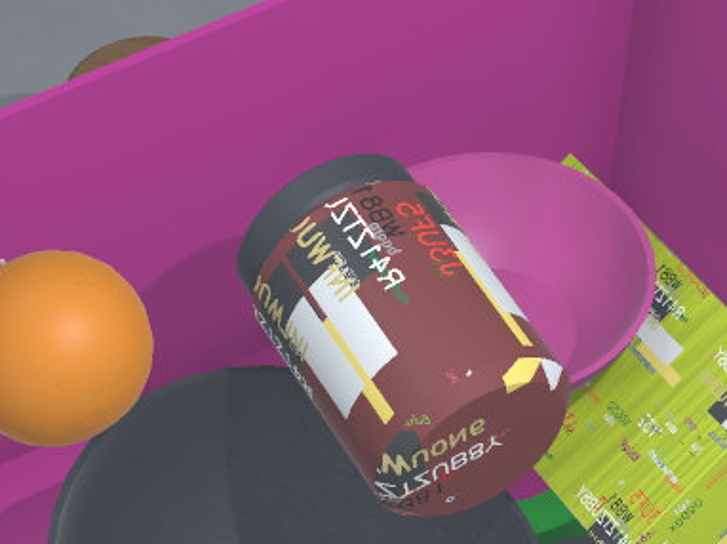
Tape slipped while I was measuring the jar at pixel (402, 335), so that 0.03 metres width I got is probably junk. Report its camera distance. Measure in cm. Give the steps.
Real size ≈ 7.9 cm
Endpoints: (308, 396), (492, 271)
Size in pixels = √((492 - 308)² + (396 - 271)²) = 222 px
Focal length ≈ 3650 px
Distance from the camera = focal length × real size / size in pixels = 3650 × 7.9 / 222 = 129.9 cm
